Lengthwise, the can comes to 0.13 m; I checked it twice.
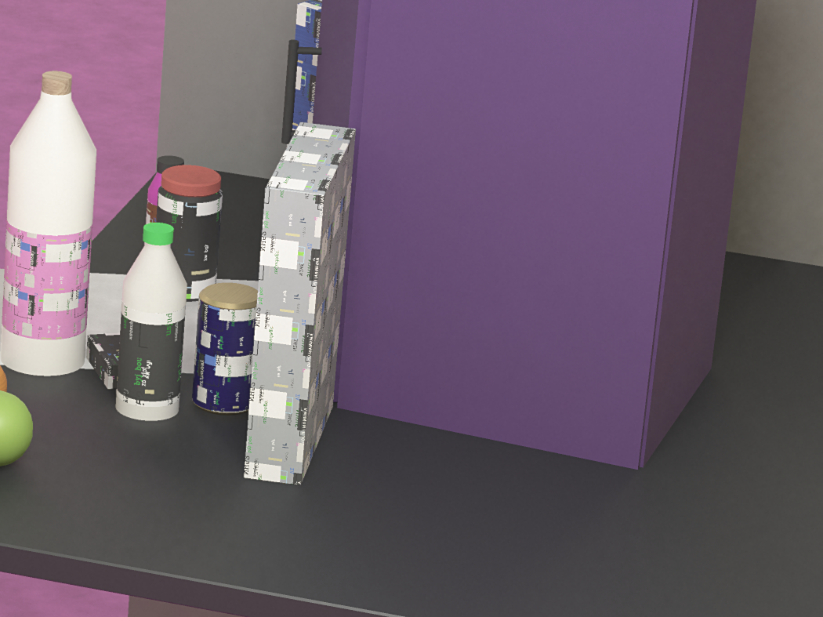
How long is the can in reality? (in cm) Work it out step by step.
Physical size ≈ 13.0 cm (given)
Answer: 13.0 cm
